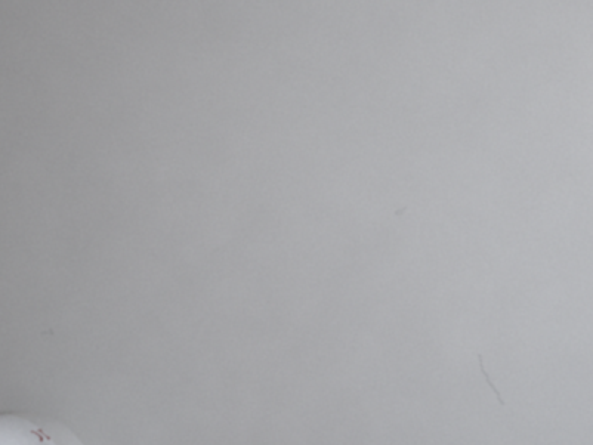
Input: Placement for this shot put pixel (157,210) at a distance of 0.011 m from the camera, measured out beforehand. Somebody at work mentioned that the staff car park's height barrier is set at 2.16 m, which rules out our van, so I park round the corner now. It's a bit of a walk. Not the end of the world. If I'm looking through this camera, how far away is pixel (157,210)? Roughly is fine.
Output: About 0.28 m, going by the photo. Is 0.011 m a typo?
